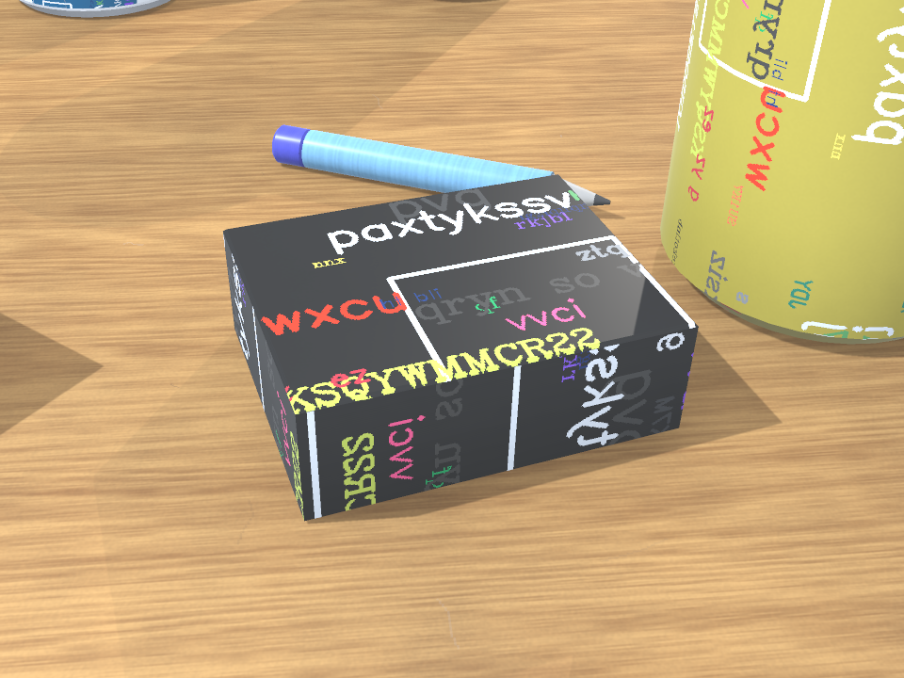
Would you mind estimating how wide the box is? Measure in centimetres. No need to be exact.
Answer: Roughly 9 centimetres
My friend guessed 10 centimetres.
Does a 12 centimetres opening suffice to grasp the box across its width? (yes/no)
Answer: Yes
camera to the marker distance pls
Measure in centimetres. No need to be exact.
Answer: Roughly 32 centimetres
